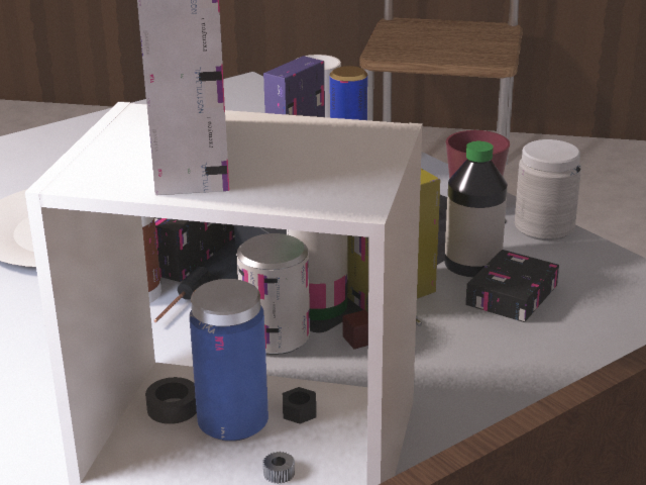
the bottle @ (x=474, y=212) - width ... 66 millimetres.
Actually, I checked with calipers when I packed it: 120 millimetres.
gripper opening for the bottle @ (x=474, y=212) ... 120 millimetres.
